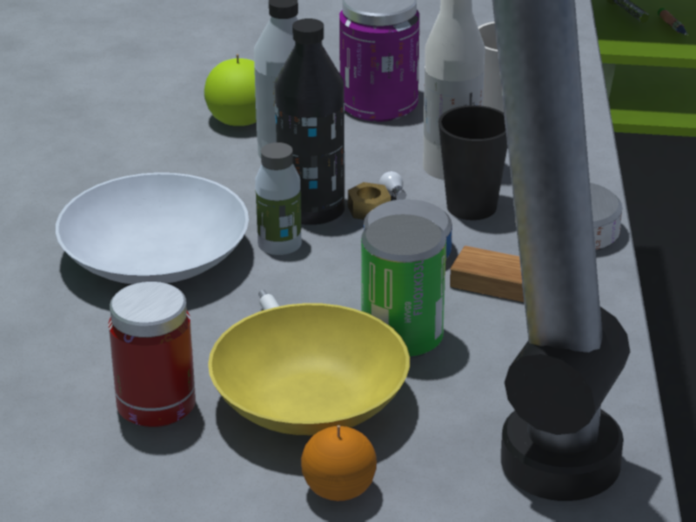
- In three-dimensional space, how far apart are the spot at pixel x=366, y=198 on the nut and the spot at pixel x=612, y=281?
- 1 ft
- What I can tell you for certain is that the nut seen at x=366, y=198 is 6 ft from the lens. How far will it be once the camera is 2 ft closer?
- 4 ft
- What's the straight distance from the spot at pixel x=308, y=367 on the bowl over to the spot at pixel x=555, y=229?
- 1 ft
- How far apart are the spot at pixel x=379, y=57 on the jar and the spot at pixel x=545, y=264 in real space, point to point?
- 2 ft
